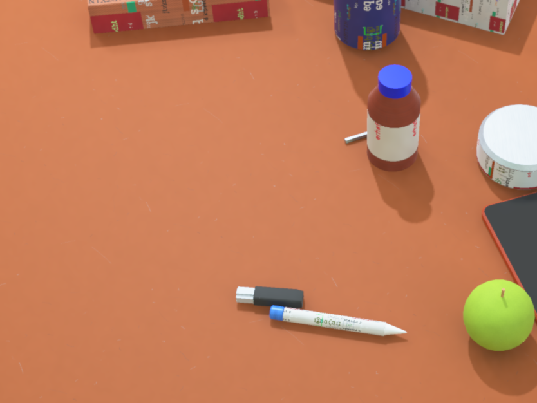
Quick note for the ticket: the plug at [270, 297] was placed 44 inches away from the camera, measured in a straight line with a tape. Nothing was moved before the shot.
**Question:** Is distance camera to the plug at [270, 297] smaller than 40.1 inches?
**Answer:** no

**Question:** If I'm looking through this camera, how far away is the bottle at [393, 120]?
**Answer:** around 46.4 inches

